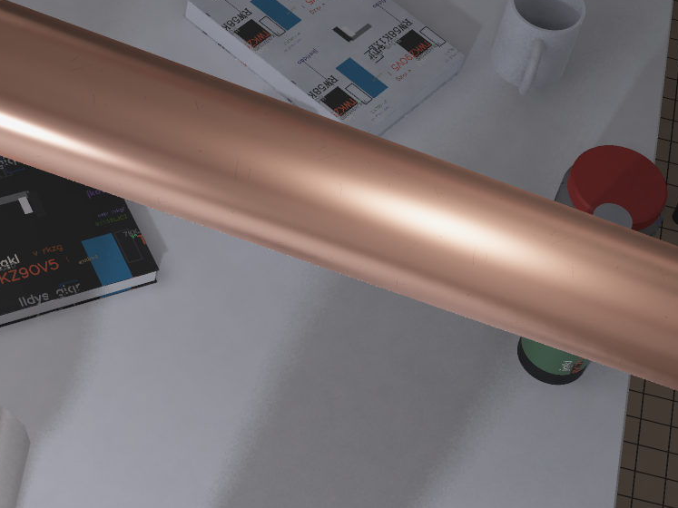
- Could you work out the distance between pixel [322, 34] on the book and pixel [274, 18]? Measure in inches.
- Approx. 1.7 inches.
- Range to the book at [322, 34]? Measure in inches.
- Approx. 72.4 inches.
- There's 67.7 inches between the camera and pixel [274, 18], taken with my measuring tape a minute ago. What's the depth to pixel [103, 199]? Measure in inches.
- Approx. 62.6 inches.
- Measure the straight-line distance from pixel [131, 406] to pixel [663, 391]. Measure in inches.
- Approx. 45.4 inches.
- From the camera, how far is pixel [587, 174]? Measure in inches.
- Approx. 62.2 inches.
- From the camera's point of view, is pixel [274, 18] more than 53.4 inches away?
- Yep.
